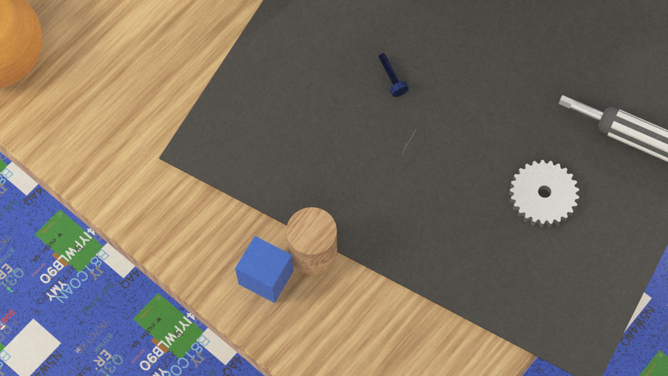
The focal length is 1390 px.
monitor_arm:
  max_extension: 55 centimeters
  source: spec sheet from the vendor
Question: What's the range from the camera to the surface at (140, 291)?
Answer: 169.2 centimeters

